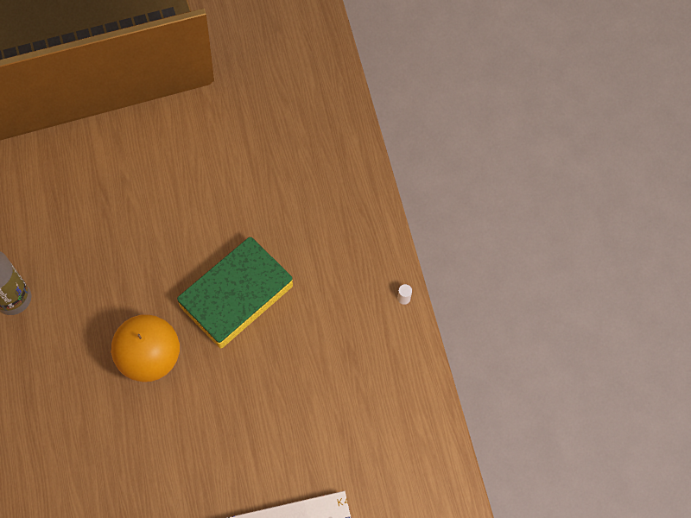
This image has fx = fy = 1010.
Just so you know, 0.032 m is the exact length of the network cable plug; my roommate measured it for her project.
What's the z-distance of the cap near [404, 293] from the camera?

I'd estimate 1.162 m.

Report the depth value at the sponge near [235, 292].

The sponge near [235, 292] sits about 1.158 m away.

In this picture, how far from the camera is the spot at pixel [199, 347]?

I'd say 1.158 m.

